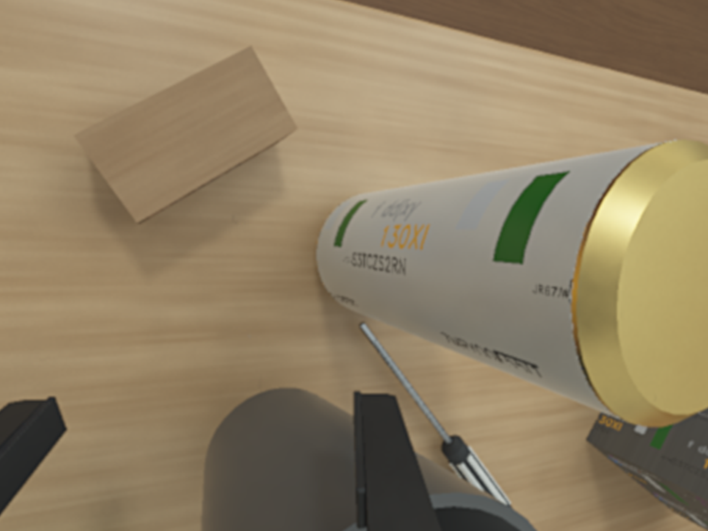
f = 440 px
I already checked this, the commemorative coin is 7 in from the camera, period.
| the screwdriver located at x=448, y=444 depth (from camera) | 9 in |
